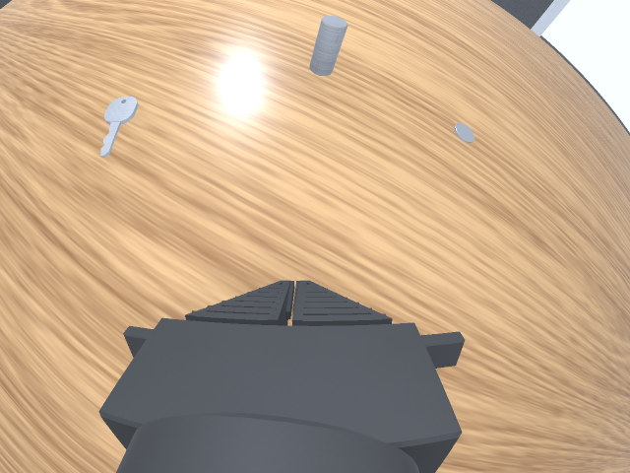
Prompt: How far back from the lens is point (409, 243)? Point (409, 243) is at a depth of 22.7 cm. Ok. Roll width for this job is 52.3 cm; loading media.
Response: 22.7 cm

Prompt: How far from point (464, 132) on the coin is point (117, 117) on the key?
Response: 35.5 cm

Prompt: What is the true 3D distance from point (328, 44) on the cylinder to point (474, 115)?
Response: 20.4 cm

